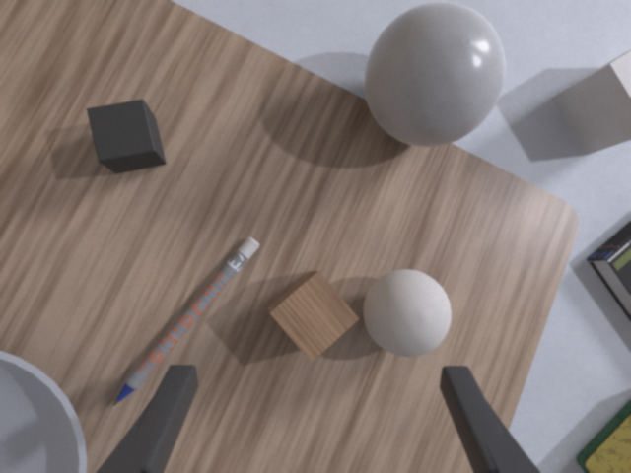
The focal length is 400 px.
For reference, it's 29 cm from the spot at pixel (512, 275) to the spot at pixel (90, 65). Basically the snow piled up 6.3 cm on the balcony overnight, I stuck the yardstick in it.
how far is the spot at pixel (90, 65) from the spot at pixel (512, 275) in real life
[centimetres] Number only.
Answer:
29
